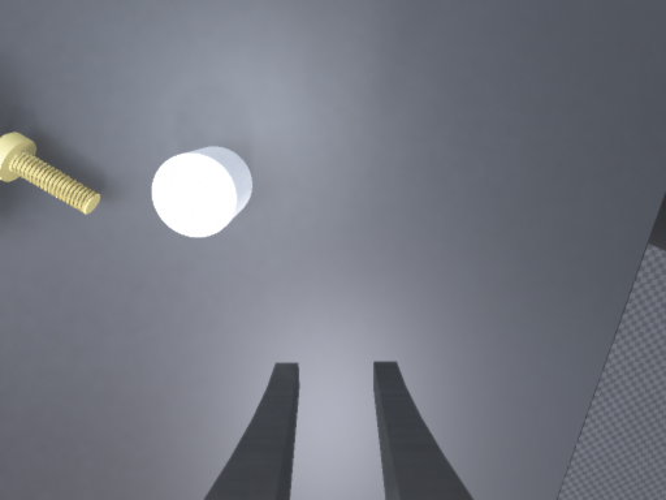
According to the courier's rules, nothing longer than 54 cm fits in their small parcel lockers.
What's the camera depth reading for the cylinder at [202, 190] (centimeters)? roughly 16.4 cm
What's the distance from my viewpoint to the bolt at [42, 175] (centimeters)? roughly 18 cm
